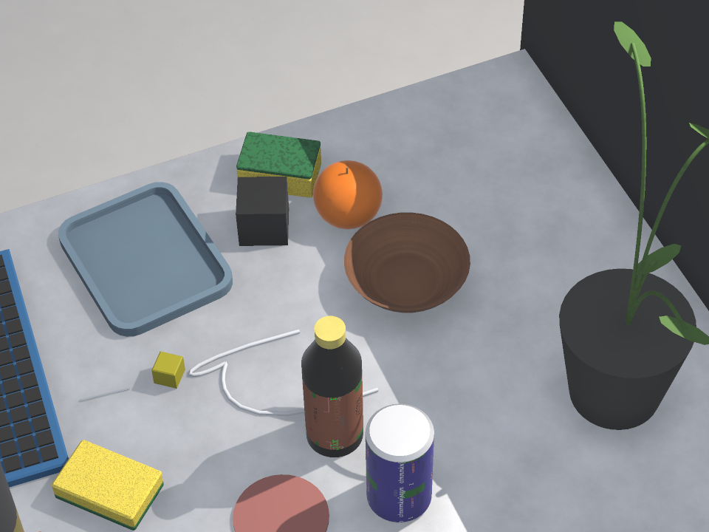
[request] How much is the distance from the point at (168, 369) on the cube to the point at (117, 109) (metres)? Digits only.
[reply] 1.32
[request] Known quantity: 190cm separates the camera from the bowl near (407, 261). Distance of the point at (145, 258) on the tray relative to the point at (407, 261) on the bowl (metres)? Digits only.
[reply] 0.3
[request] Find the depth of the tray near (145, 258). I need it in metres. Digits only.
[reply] 1.91
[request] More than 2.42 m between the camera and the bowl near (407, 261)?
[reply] No.
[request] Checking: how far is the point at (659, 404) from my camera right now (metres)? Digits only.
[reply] 1.75
